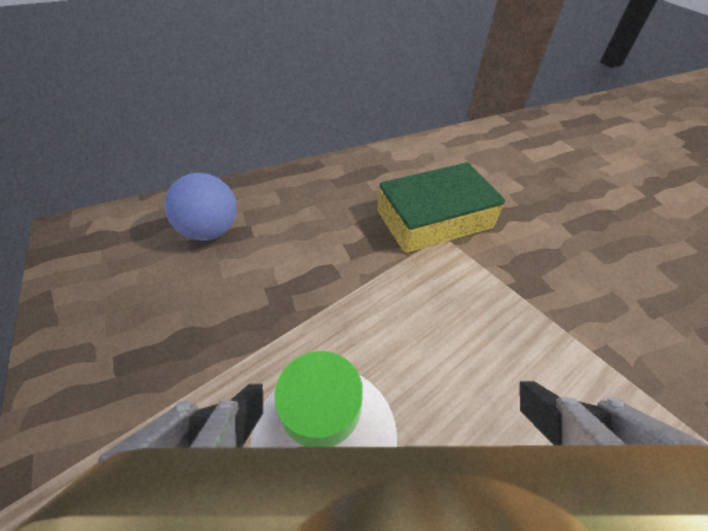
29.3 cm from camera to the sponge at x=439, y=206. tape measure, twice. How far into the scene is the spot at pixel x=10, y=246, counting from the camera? 111.3 cm
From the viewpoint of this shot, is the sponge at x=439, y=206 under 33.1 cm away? Yes
